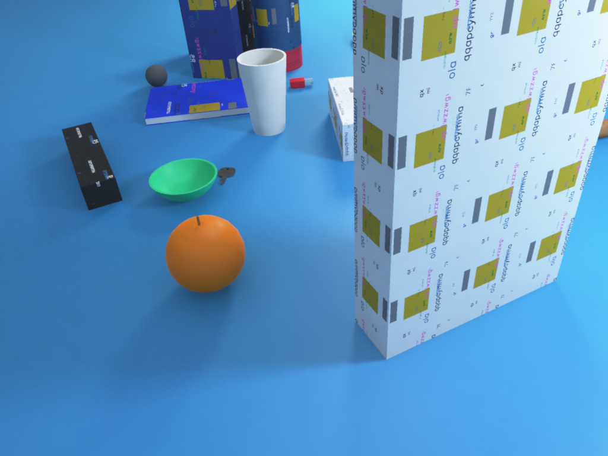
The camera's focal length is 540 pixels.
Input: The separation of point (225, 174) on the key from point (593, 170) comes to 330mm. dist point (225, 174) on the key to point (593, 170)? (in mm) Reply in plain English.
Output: Straight line: 330mm.
